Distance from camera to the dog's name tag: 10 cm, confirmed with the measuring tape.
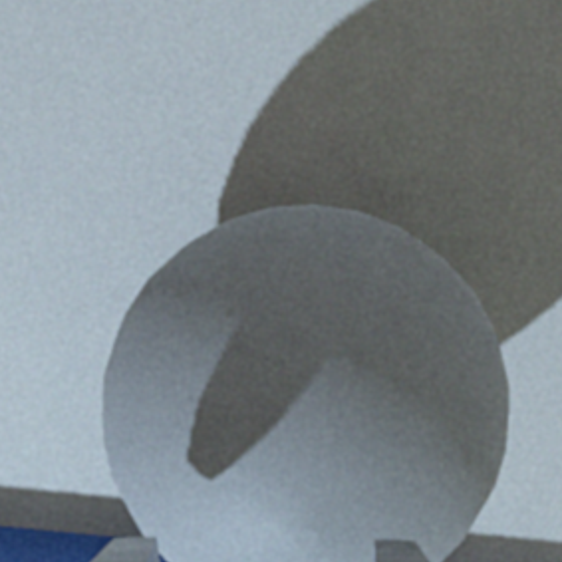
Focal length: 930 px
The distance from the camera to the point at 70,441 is 20 cm.
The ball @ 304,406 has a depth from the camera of 12 cm.
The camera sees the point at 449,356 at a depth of 13 cm.
